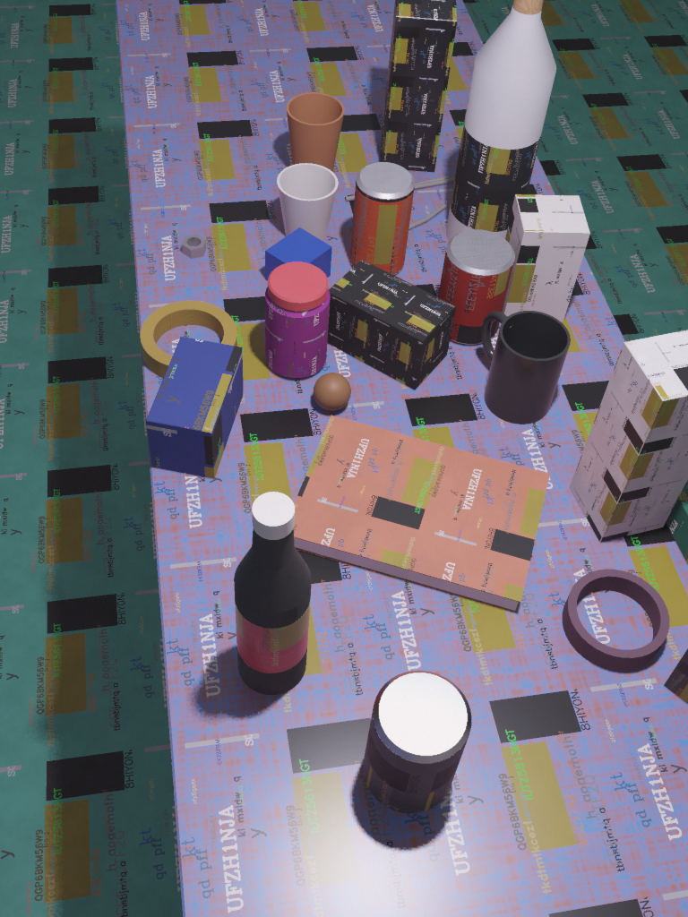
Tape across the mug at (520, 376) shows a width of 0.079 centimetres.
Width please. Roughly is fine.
Roughly 7 centimetres. The 0.079 centimetres figure must have the wrong number or unit.

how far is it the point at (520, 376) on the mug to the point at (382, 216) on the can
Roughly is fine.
about 26 centimetres

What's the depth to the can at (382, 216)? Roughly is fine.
about 116 centimetres

